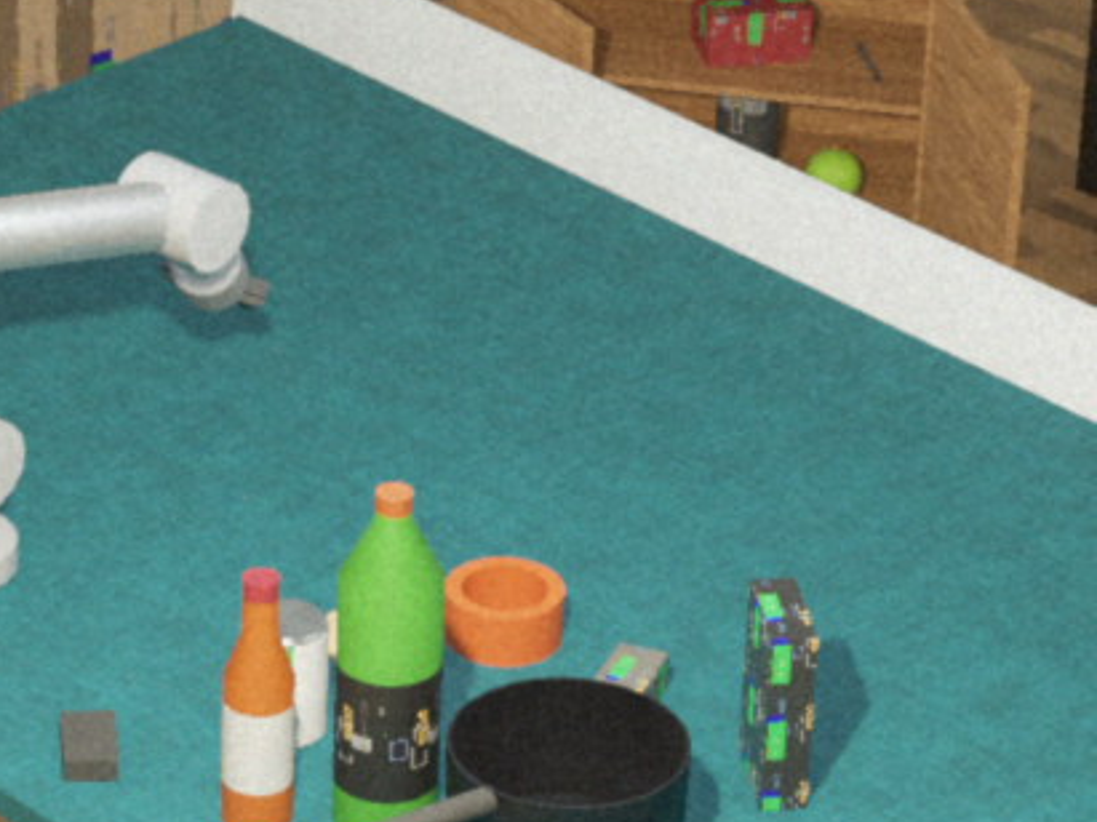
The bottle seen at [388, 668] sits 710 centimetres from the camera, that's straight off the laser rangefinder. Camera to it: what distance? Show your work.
Distance ~ 710.0 cm (your figure)
Answer: 710.0 cm
